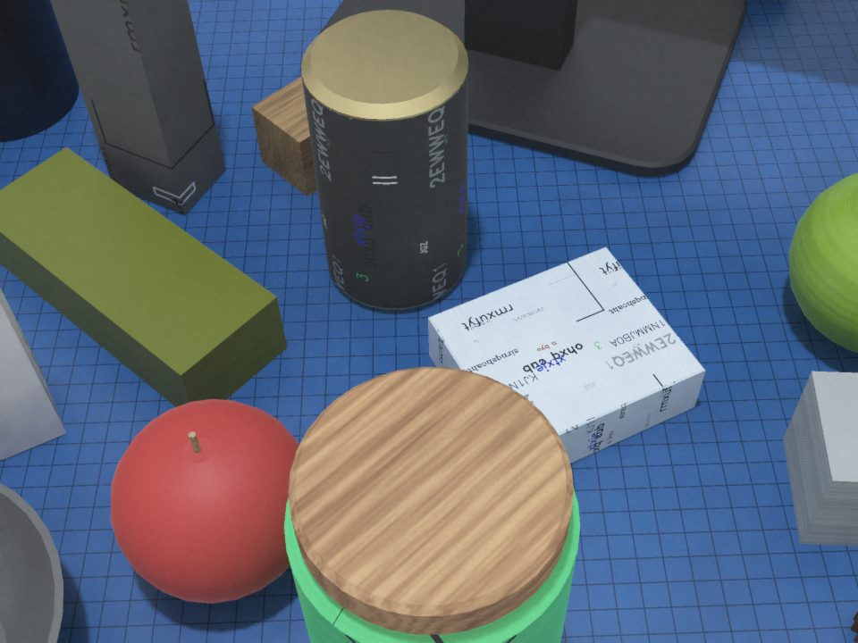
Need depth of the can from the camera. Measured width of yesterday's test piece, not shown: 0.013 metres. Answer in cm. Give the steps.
Physical size ≈ 6.3 cm
Edges: (313, 159), (466, 159)
Size in pixels = 466 - 313 = 153 px
Focal length ≈ 1110 px
Distance = focal length · physical size / size in pixels = 1110 · 6.3 / 153 = 45.7 cm
